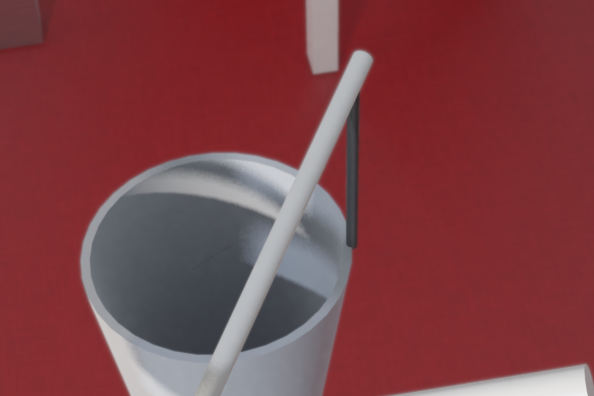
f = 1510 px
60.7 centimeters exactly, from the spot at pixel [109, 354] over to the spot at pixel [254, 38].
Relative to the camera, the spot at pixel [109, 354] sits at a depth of 190.5 centimeters.
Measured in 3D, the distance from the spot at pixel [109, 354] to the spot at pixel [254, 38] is 60.7 centimeters.
